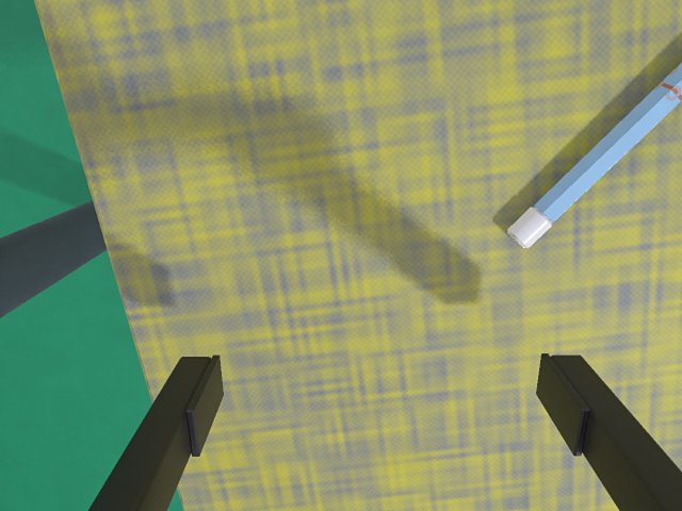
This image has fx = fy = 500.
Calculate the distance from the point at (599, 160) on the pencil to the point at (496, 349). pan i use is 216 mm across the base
approximately 78 mm
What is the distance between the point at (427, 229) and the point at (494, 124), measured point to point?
approximately 42 mm
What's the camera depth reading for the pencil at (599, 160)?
approximately 162 mm
